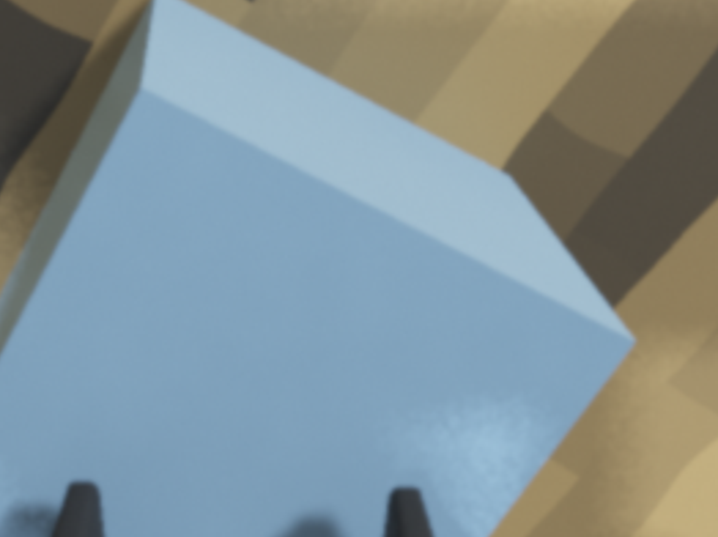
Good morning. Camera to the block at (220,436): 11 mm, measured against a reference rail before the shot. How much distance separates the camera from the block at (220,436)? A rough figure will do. About 11 cm, going by the photo. Is 11 mm a typo?
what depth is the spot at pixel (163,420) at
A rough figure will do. 11 cm
